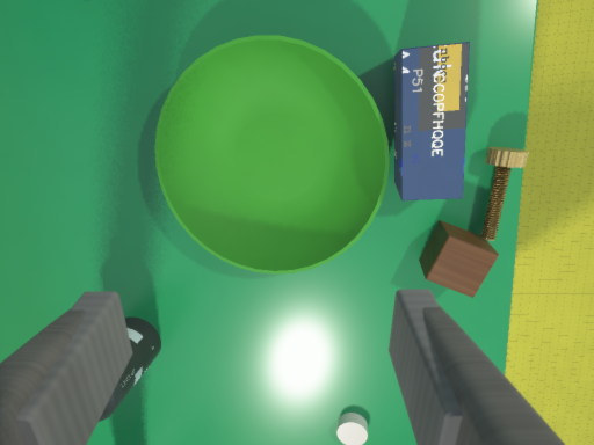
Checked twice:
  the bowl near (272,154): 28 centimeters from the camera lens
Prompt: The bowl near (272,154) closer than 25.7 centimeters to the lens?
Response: no

